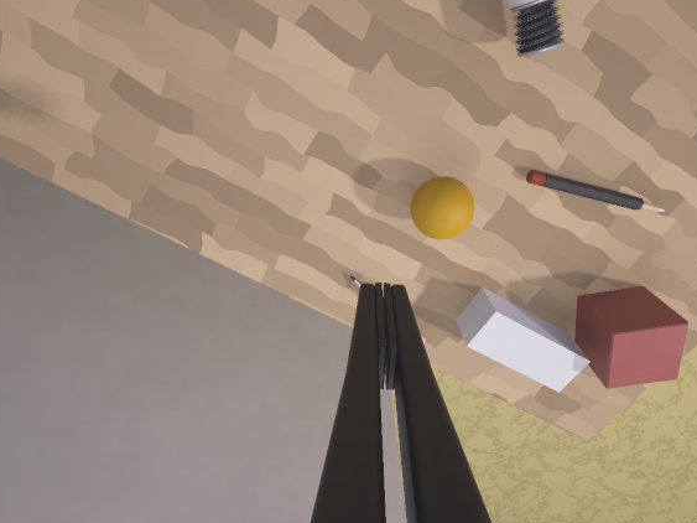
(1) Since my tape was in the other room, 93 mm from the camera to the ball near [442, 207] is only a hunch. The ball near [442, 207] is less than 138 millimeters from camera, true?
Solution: no
